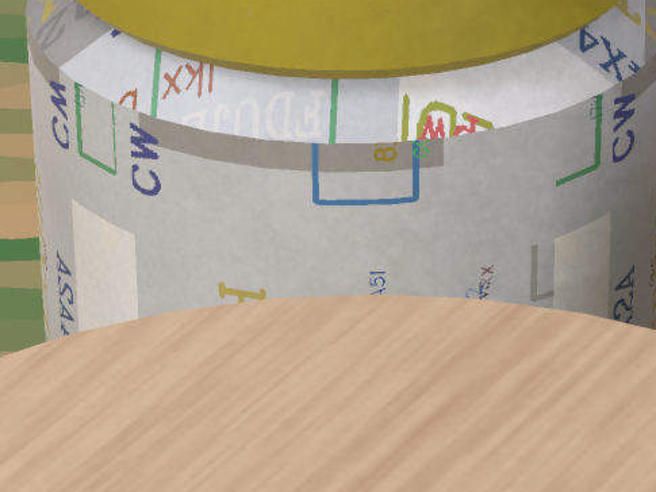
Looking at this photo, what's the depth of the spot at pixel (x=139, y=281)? ~38 cm
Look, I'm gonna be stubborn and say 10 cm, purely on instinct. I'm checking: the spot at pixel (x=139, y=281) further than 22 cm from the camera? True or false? true
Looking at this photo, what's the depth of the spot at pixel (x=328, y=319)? ~21 cm
